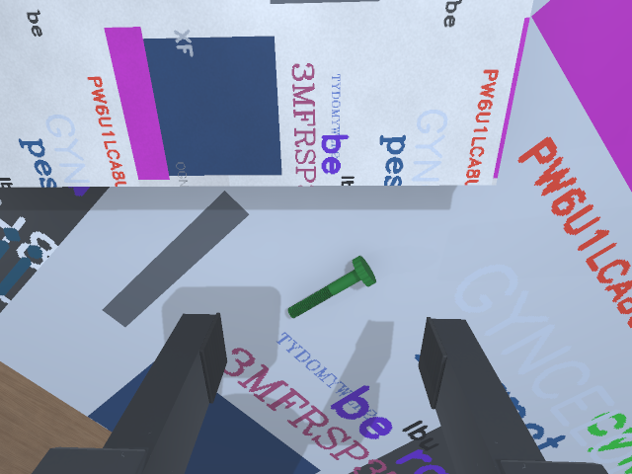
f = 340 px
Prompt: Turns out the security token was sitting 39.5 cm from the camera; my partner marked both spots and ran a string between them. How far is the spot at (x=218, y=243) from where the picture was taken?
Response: 16 cm

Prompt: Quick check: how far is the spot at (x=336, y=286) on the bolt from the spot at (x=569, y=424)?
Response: 16.9 cm

